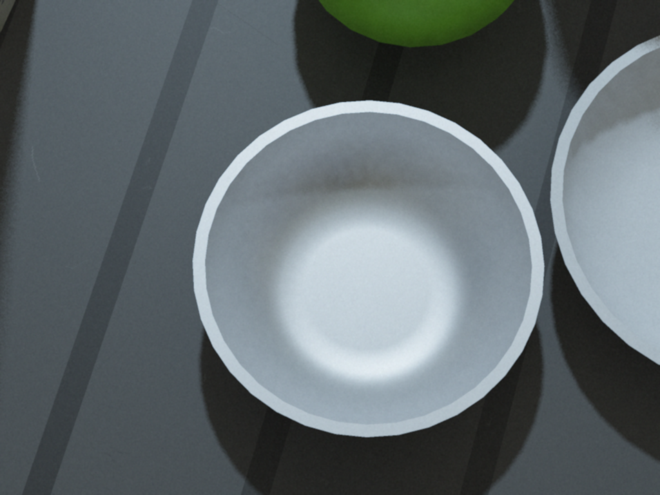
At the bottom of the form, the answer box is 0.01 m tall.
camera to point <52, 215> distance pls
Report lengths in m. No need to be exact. Roughly 0.45 m.
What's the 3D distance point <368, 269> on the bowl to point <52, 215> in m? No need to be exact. Looks like 0.09 m.
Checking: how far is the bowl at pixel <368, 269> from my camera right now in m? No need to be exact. Around 0.44 m.
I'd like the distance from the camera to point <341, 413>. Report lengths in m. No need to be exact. Close to 0.42 m.
